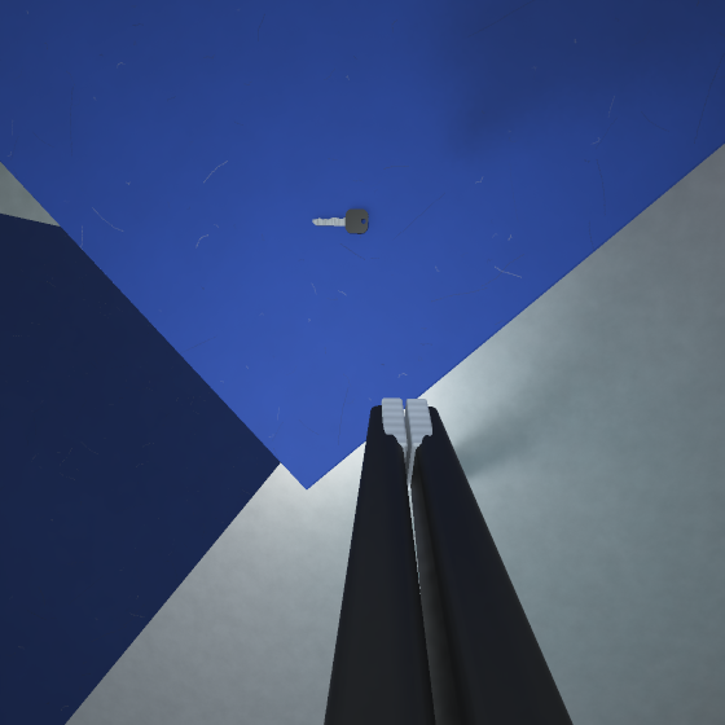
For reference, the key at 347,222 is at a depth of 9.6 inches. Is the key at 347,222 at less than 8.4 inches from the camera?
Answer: No.
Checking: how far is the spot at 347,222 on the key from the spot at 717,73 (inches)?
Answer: 9.3 inches.
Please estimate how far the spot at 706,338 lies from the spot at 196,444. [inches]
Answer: 43.9 inches.
